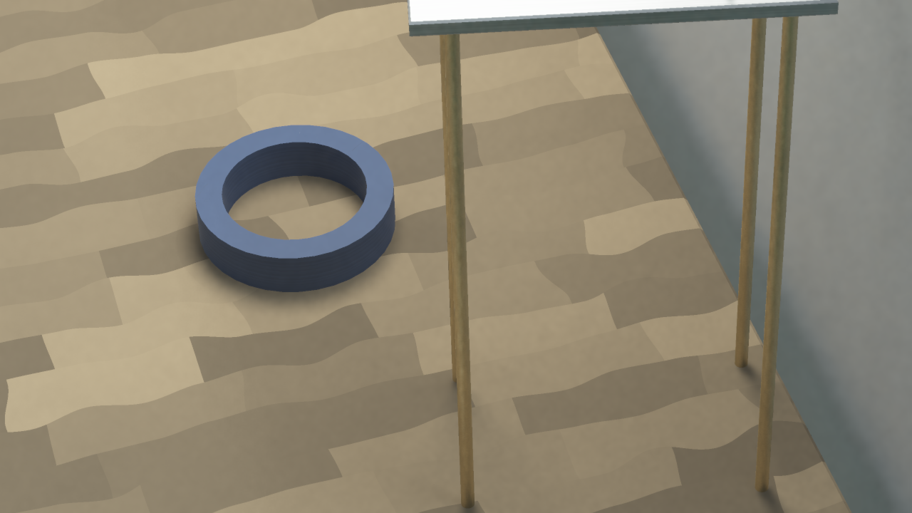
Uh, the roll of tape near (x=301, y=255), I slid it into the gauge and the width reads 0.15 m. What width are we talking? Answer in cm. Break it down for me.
True size: about 15.0 cm, as given
Answer: 15.0 cm
